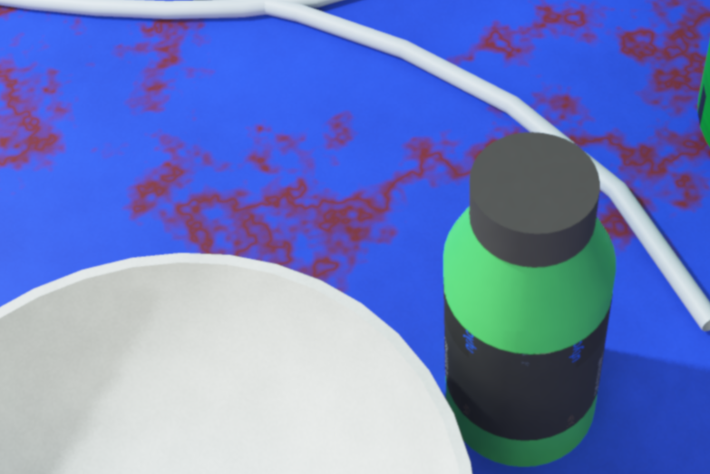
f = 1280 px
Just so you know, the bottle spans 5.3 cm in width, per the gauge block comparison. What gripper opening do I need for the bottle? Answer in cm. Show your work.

True size ≈ 5.3 cm (given)
There's nothing to calculate: the width is 5.3 cm.
